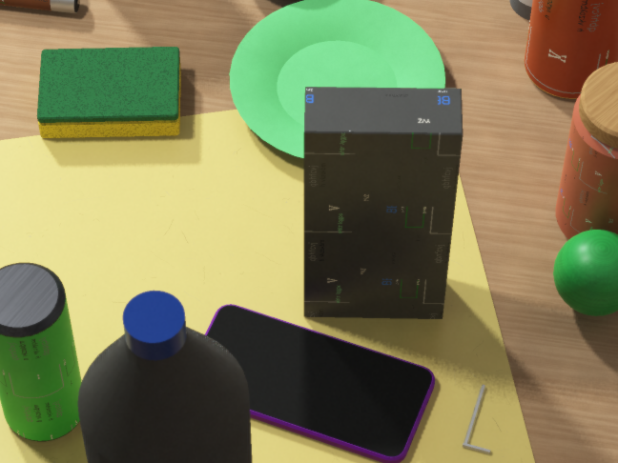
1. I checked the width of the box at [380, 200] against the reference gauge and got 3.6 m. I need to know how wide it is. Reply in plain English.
I think there's been a mix-up: it looks like 3.6 inches, not 3.6 m.
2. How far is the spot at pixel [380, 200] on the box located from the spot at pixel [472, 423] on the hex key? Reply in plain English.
6.5 inches or so.
